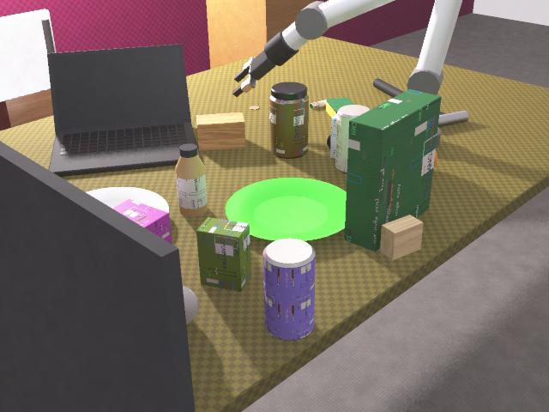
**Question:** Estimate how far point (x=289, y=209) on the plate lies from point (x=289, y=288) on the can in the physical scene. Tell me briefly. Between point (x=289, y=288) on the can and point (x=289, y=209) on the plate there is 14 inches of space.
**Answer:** Straight line: 14 inches.

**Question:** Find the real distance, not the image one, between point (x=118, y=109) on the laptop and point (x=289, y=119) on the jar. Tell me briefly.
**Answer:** I get 16.4 inches.

